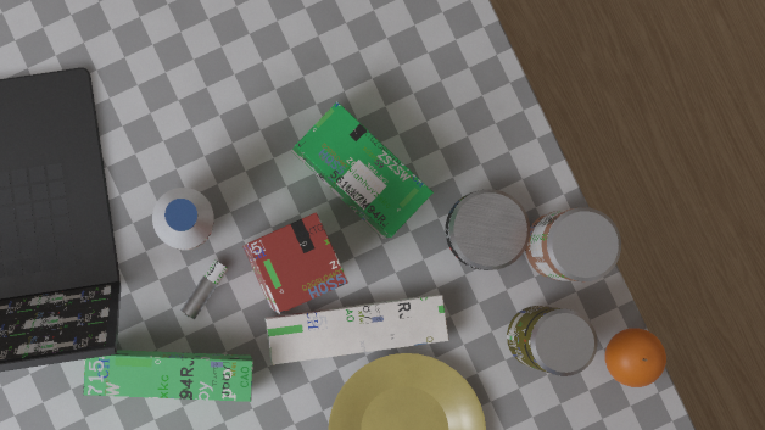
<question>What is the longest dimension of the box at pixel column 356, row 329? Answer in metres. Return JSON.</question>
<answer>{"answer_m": 0.19}</answer>
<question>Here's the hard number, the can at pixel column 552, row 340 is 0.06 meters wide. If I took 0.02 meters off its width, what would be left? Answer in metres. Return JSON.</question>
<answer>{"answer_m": 0.04}</answer>
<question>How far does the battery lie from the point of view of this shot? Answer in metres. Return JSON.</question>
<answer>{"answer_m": 1.47}</answer>
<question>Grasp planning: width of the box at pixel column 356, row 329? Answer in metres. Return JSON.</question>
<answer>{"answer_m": 0.05}</answer>
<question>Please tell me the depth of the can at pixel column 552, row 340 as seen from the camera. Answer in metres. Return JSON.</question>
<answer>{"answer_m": 1.37}</answer>
